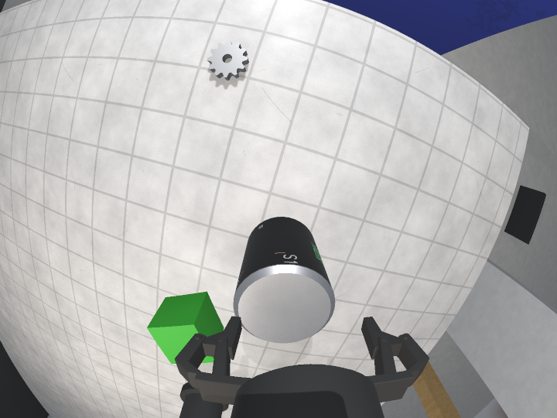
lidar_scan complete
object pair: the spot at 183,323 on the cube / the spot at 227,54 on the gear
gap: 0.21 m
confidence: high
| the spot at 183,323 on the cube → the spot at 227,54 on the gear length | 0.21 m |
